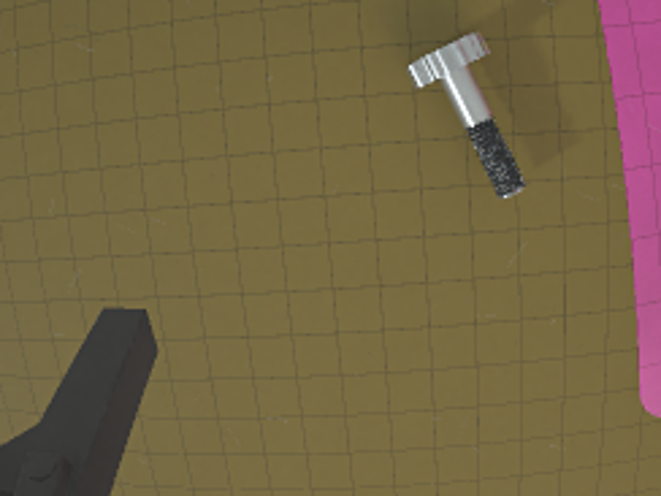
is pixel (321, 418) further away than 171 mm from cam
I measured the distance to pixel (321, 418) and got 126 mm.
nope
